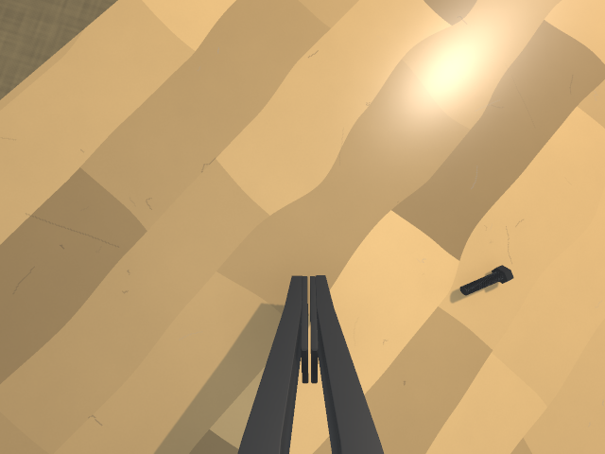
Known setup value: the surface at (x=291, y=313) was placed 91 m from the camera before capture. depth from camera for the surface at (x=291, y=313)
That 91 m doesn't fit this picture. I'd estimate 91 mm.
